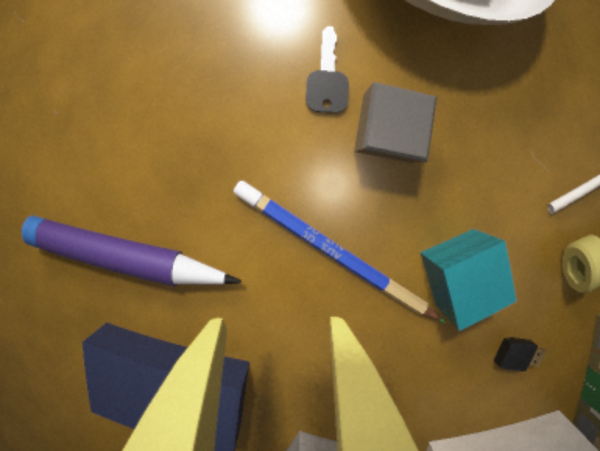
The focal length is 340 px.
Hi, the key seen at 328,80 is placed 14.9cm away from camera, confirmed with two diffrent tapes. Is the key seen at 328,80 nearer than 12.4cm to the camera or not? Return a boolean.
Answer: False
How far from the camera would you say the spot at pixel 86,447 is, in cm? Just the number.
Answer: 19.7
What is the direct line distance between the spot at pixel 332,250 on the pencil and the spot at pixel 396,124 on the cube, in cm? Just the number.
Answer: 6.4
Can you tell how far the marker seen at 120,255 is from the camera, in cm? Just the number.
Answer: 15.1
